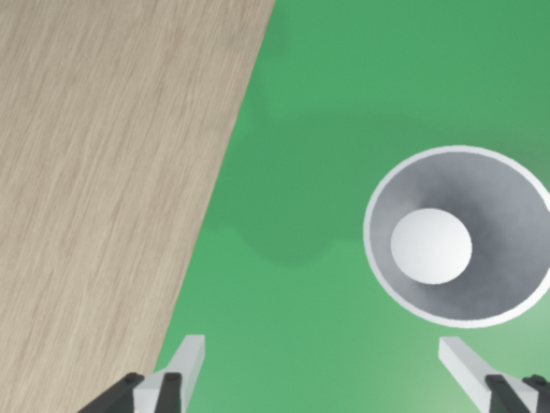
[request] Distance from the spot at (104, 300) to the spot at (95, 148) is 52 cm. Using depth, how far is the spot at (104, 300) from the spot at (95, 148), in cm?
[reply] 52 cm.
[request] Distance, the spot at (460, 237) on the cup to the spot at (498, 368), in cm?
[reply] 10.5 cm.
